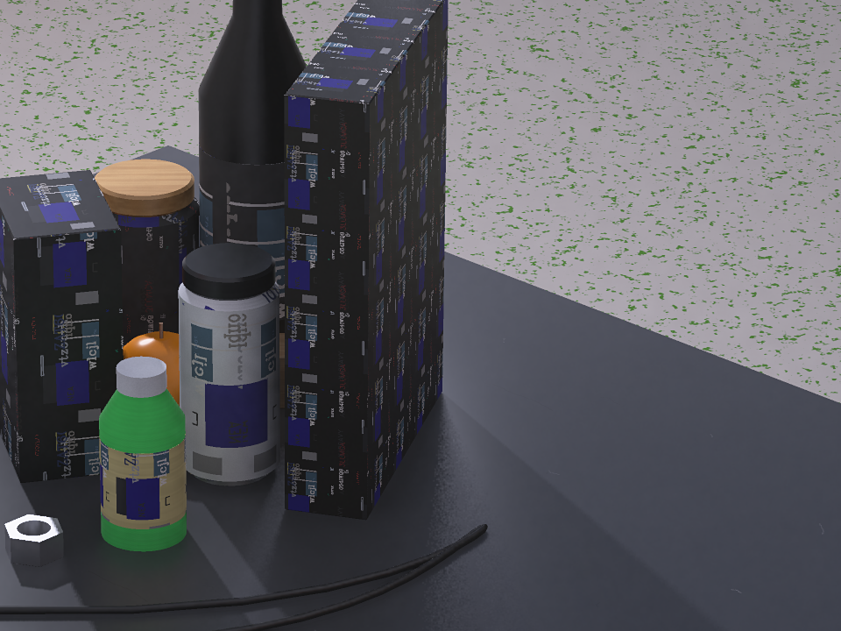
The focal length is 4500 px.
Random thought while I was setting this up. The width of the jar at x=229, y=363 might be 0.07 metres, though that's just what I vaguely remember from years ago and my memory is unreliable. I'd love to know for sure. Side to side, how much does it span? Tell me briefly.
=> I'd estimate 0.06 metres.
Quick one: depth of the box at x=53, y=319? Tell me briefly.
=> I'd estimate 2.74 metres.
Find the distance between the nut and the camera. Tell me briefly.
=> 2.68 metres from the camera.
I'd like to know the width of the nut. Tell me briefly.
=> I'd put it at 0.03 metres.
